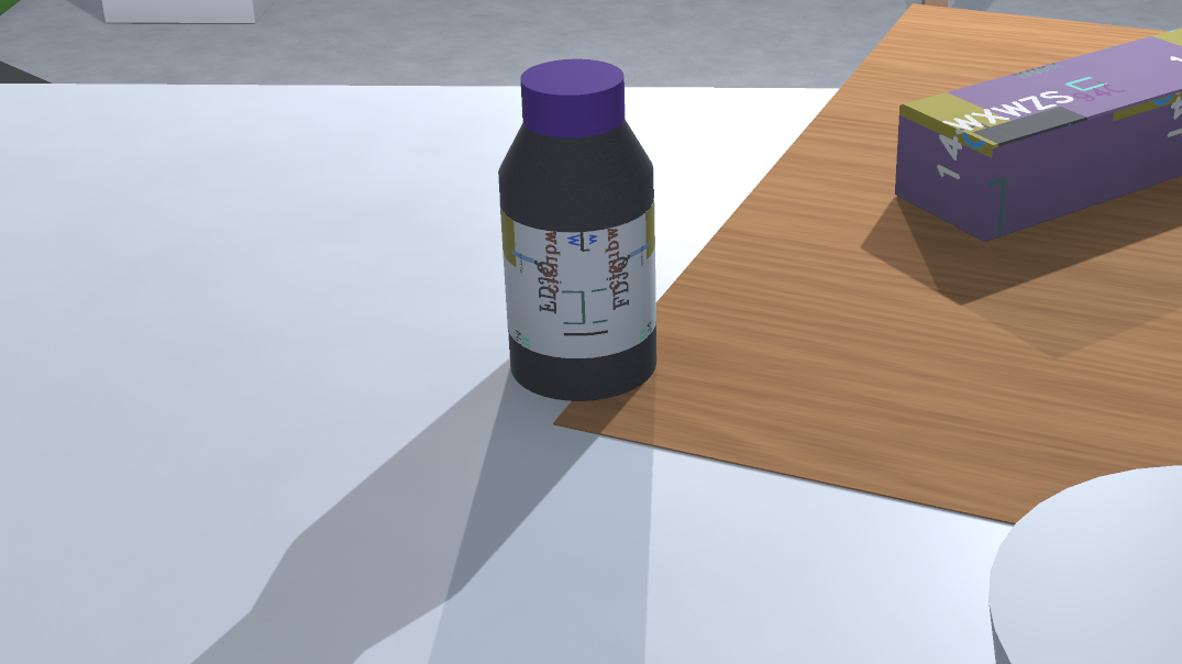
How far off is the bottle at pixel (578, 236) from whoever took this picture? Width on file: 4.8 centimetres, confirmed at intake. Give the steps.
True size ≈ 4.8 cm, as given
Opposite edges: (502, 232), (654, 228)
Size in pixels = √((654 - 502)² + (232 - 228)²) = 152 px
Focal length ≈ 1620 px
Depth = focal length × true size / size in pixels = 1620 × 4.8 / 152 = 51.2 cm
